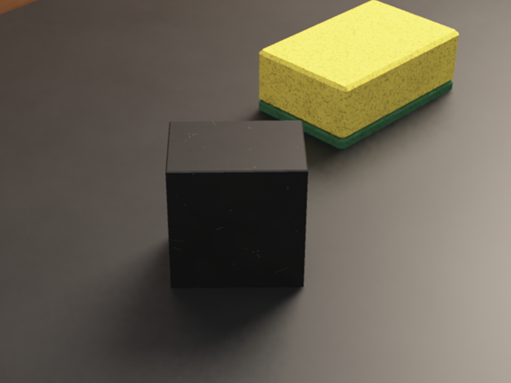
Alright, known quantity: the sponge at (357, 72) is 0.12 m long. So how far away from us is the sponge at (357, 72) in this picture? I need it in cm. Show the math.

Real size ≈ 12.0 cm, as given
Endpoints: (269, 114), (454, 31)
Apparent size = sqrt((454 - 269)^2 + (114 - 31)^2) = 203 px
Focal length ≈ 1100 px
Distance from the camera = focal length * real size / apparent size = 1100 * 12.0 / 203 = 65.0 cm
